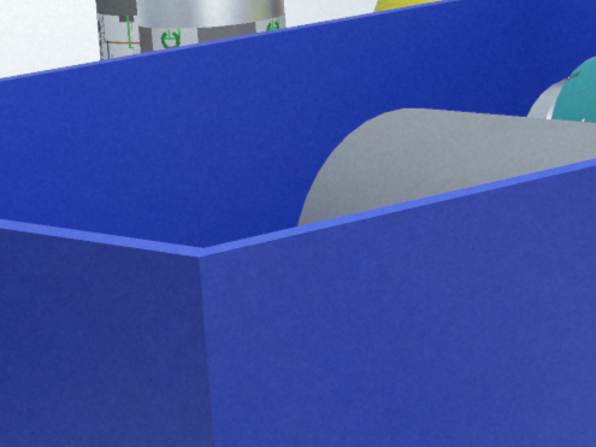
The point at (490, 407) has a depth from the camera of 740 mm.
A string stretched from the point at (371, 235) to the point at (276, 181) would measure 368 mm.
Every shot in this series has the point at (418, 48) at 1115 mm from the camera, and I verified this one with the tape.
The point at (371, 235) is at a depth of 710 mm.
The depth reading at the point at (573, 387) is 757 mm.
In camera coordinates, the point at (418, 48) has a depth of 1115 mm.
